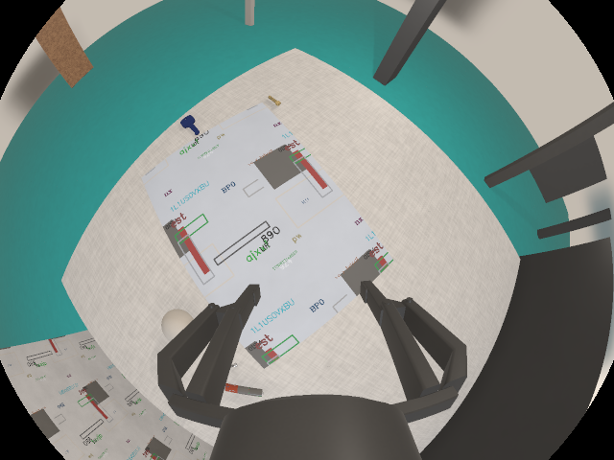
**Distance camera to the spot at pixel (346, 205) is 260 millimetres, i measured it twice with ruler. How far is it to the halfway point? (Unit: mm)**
That would be 130 millimeters.

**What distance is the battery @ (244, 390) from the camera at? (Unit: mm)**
185 millimeters from the camera.

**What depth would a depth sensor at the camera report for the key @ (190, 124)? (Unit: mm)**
Depth: 246 millimeters.

